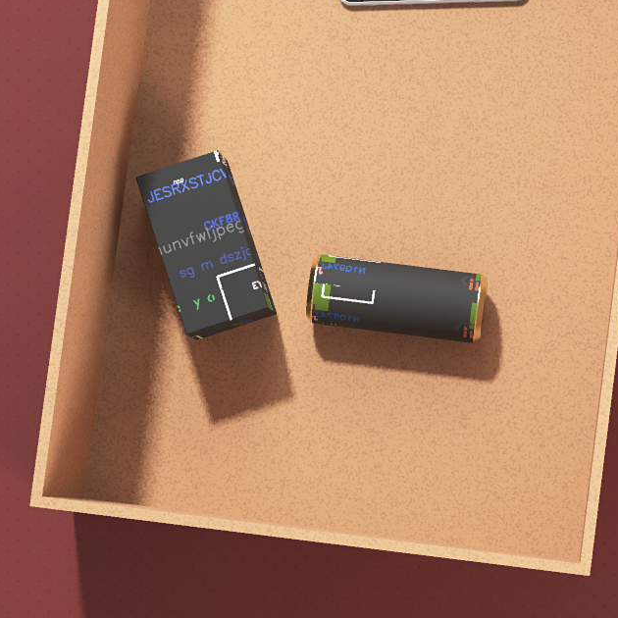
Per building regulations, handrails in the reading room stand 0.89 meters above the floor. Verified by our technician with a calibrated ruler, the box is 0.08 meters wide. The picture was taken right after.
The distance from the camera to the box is 3.11 meters.
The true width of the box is 0.08 meters.
